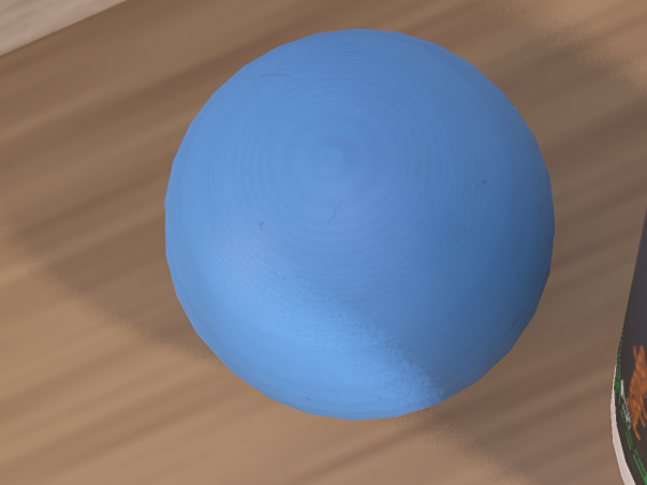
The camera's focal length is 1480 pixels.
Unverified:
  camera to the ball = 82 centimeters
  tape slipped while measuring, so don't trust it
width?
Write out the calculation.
Depth ≈ 20.4 cm
Edge pixels: (165, 224), (554, 224)
Span in the image = 554 - 165 = 389 px
Real span = depth × span in the image / focal length = 20.4 × 389 / 1480 = 5.4 cm
